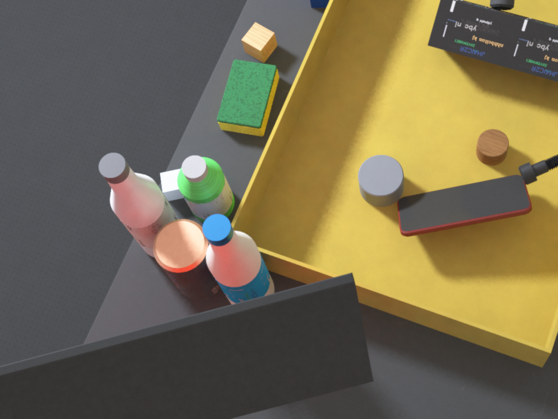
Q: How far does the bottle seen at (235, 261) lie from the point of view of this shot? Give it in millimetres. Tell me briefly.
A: The camera is 1047 millimetres from the bottle seen at (235, 261).
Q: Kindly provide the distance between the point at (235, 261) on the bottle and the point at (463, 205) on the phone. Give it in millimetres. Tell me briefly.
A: It comes to 305 millimetres.
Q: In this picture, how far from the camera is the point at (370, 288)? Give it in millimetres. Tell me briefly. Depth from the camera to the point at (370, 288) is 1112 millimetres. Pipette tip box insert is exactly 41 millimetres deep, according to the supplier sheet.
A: 1112 millimetres.
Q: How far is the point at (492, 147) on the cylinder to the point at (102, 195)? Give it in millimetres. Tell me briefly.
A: It comes to 1230 millimetres.
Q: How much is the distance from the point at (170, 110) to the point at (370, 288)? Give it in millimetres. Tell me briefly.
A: 1273 millimetres
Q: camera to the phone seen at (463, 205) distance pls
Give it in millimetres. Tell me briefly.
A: That's 1168 millimetres.
